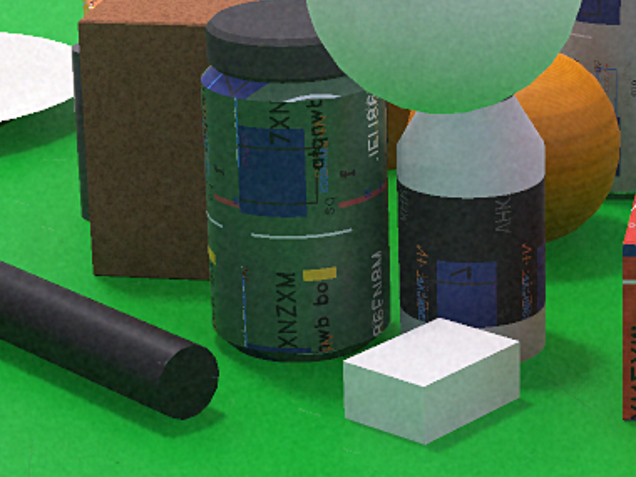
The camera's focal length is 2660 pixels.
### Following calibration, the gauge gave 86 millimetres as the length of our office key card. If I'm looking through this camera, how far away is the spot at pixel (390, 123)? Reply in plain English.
Roughly 1089 millimetres.

